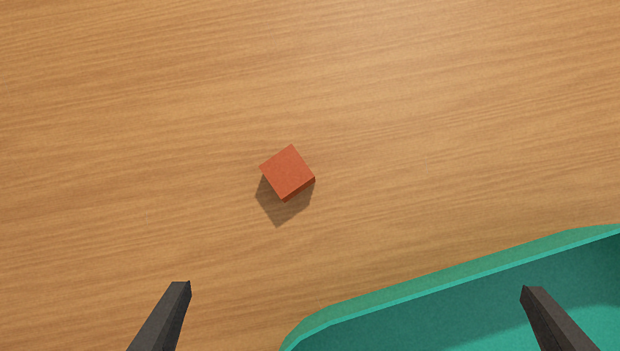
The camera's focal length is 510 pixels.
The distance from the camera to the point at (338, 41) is 31.6 cm.
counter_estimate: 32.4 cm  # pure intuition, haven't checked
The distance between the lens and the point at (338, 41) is 31.6 cm.
